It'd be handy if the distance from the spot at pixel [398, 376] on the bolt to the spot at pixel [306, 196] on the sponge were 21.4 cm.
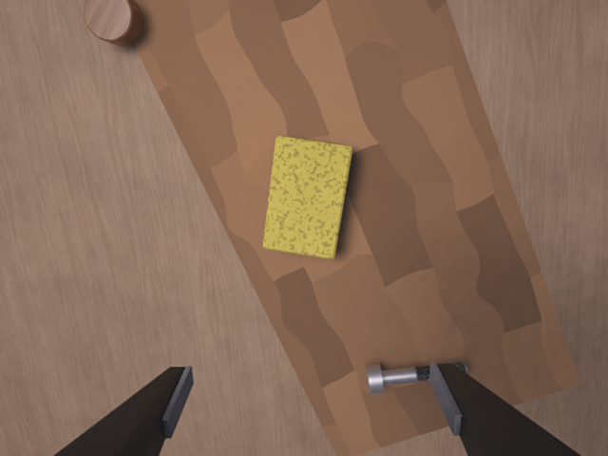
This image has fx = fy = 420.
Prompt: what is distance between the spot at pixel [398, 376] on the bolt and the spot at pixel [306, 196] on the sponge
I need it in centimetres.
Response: 21.1 cm

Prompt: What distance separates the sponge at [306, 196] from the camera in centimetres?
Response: 38.2 cm

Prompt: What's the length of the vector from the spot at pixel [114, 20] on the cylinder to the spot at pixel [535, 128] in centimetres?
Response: 39.5 cm

